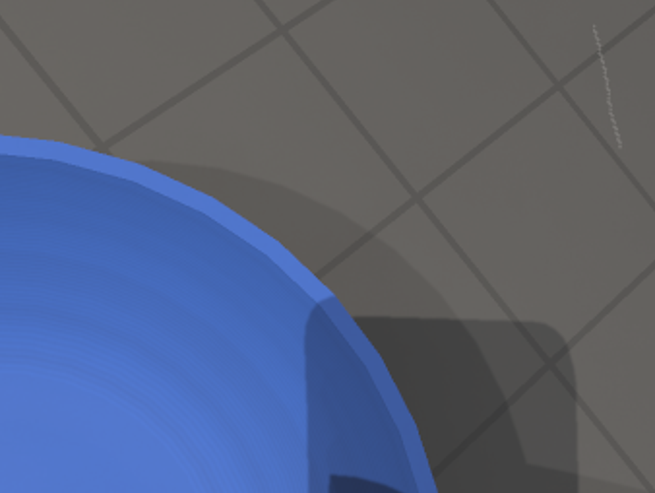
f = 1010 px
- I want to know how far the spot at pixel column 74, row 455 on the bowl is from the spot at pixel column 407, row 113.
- Approx. 9.4 cm.
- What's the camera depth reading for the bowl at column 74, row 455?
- Approx. 17.8 cm.
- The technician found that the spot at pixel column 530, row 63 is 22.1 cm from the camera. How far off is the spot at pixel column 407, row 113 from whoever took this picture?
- Approx. 21.1 cm.
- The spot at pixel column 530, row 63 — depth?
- 22.1 cm.
